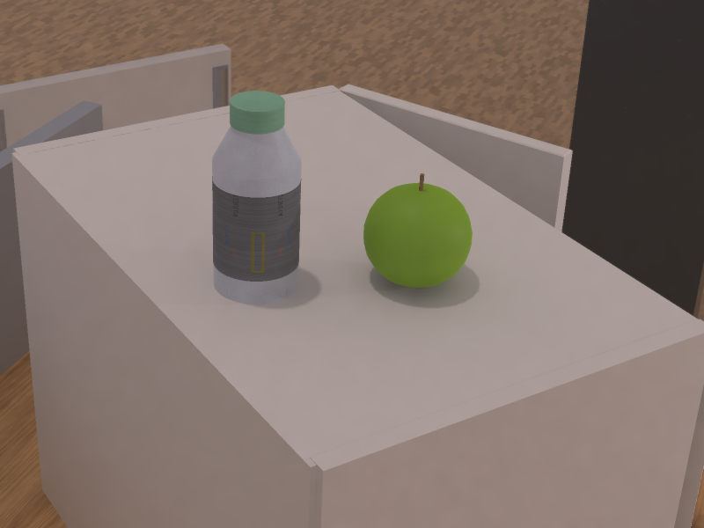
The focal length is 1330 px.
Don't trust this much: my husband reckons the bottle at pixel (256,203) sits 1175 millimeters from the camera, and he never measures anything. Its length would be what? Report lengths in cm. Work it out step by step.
Distance from the camera ≈ 74.7 cm
Edges: (256, 91), (256, 304)
Size in the image = 304 − 91 = 213 px
Physical size = distance from the camera × size in the image / focal length = 74.7 × 213 / 1330 = 12.0 cm
